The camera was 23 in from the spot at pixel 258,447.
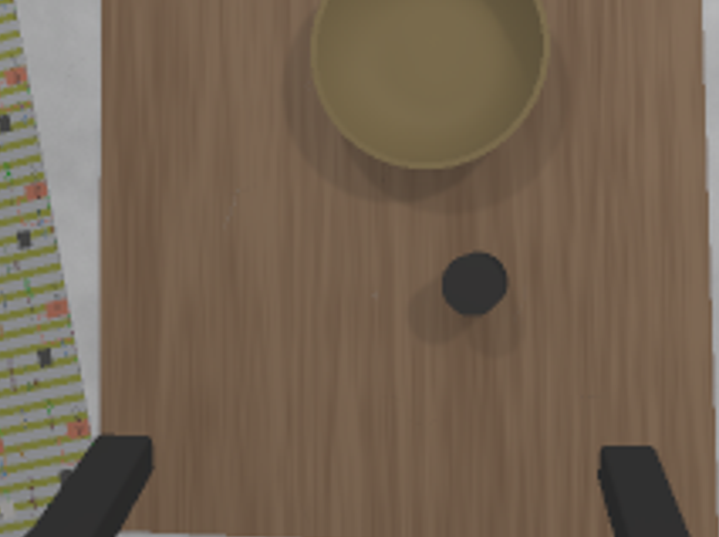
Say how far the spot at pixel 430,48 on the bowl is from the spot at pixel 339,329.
7.5 in
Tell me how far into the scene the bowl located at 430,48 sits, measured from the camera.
20.9 in
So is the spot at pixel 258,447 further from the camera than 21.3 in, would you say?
yes
